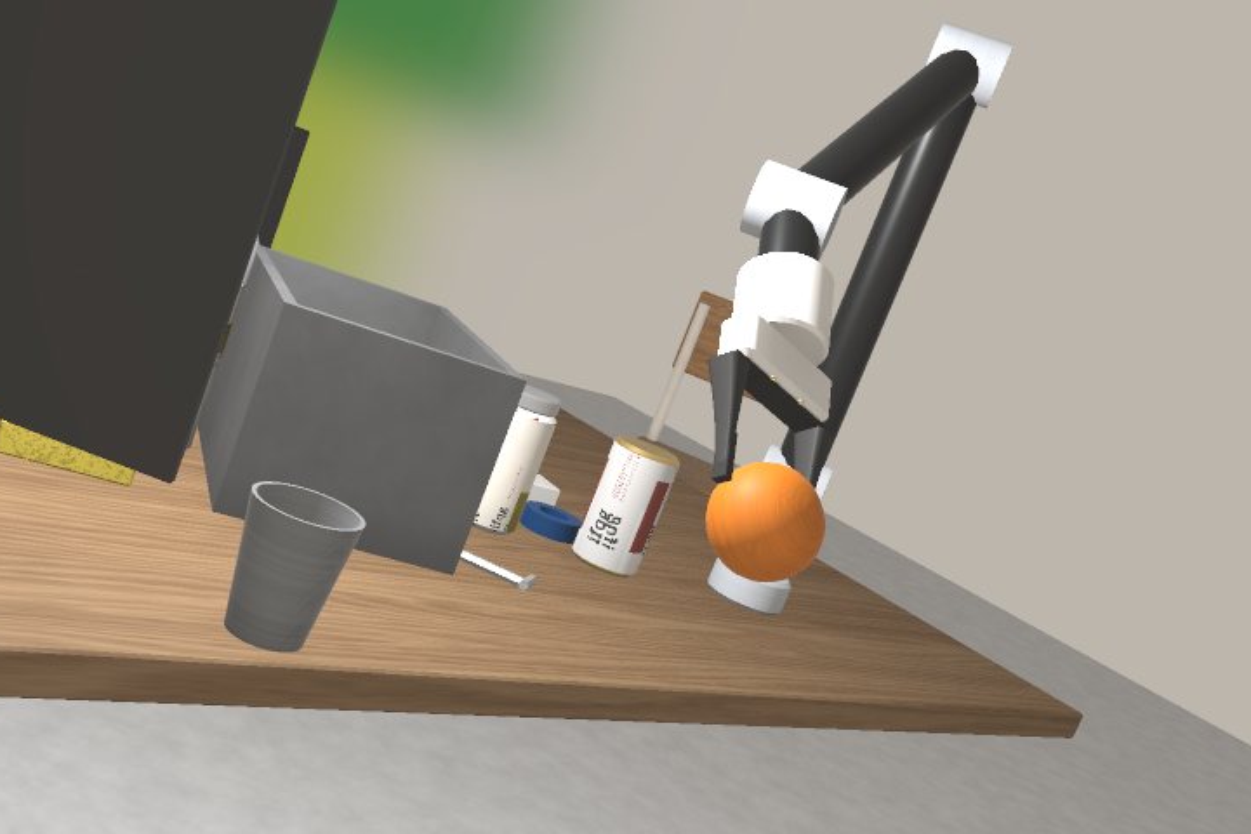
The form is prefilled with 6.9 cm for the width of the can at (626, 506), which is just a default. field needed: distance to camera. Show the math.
Actual size ≈ 6.5 cm
Endpoints: (592, 494), (657, 520)
Size in pixels = √((657 − 592)² + (520 − 494)²) = 70 px
Focal length ≈ 1370 px
Depth = focal length × actual size / size in pixels = 1370 × 6.5 / 70 = 127.2 cm
